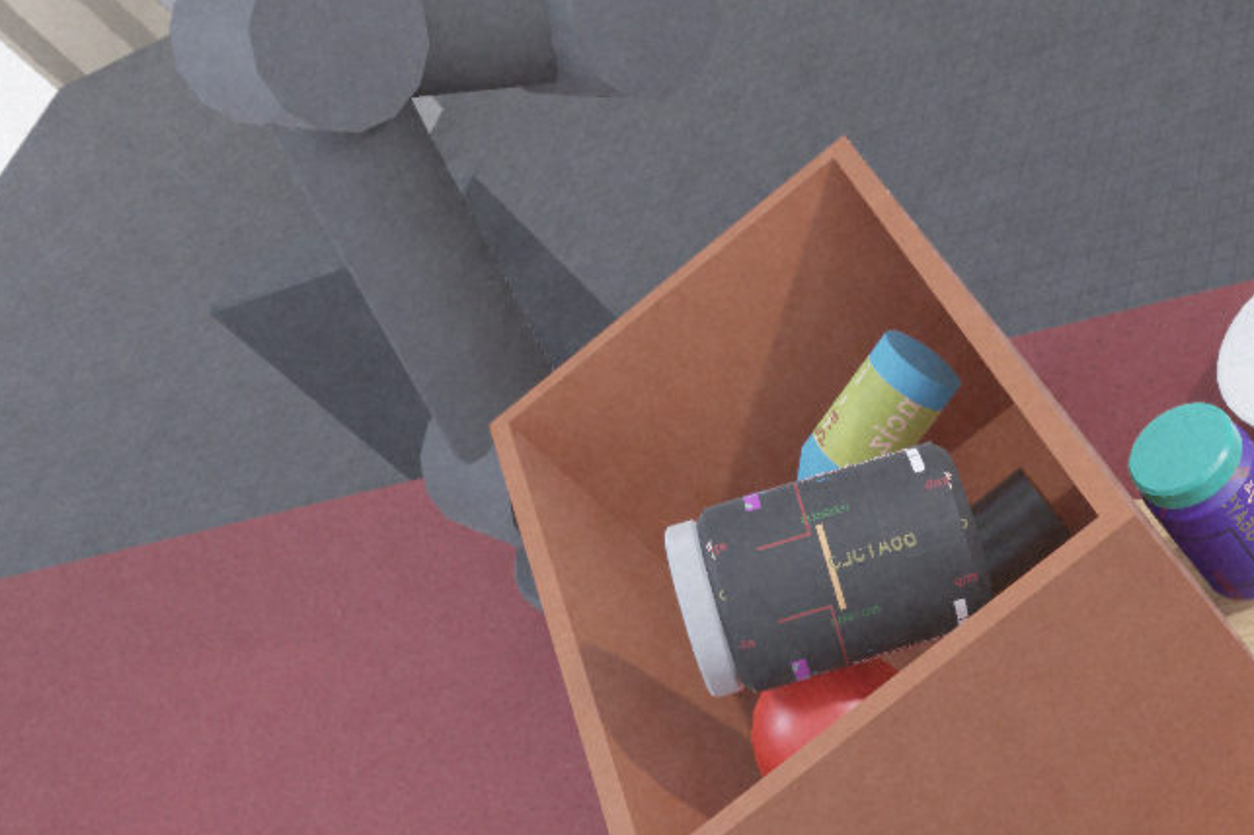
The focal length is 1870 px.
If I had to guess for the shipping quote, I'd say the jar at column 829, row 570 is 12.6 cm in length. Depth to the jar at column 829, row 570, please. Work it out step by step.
True size ~ 13.2 cm
Endpoints: (682, 615), (976, 528)
Apparent size = sqrt((976 - 682)**2 + (615 - 528)**2) = 307 px
Depth = focal length * true size / apparent size = 1870 * 13.2 / 307 = 80.4 cm
